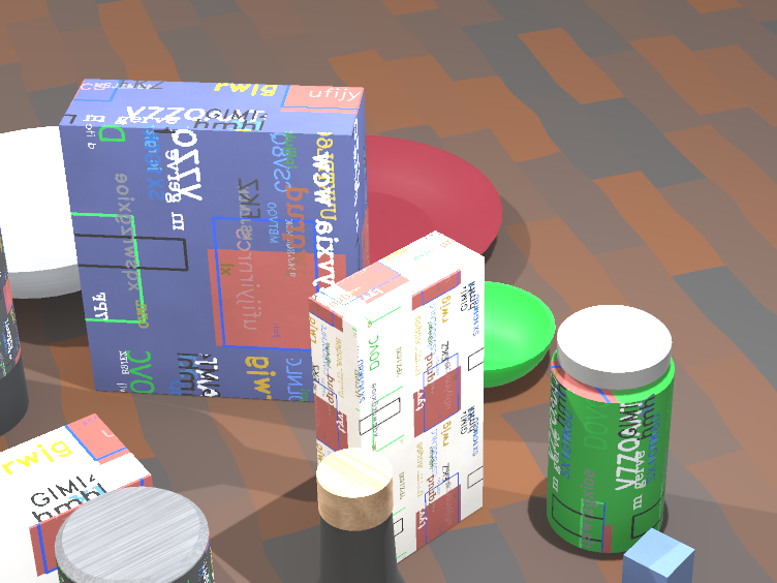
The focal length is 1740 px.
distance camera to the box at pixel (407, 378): 35.9 inches
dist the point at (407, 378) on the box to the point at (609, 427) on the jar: 4.3 inches
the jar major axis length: 5.5 inches
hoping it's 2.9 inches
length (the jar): 5.5 inches
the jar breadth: 2.5 inches
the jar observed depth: 36.2 inches
